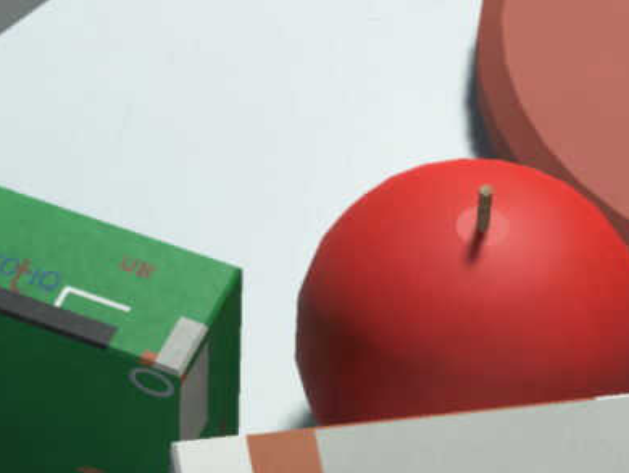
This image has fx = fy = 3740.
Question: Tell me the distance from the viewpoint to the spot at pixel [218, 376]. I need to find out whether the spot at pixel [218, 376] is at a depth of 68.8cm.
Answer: Estimated at 69.2cm.

